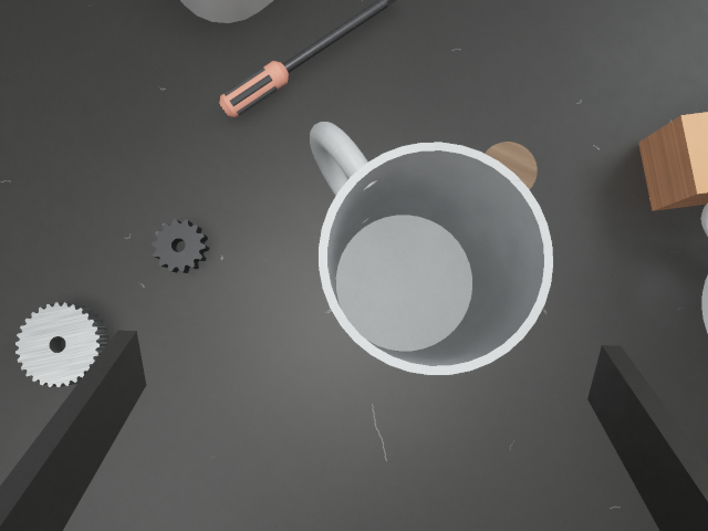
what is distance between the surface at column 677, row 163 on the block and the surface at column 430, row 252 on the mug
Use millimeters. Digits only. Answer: 132
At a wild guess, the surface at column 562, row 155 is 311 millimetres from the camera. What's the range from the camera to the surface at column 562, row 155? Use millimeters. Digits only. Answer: 309
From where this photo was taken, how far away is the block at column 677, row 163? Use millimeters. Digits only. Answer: 278
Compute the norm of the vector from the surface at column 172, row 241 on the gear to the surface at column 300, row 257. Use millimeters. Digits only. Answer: 69
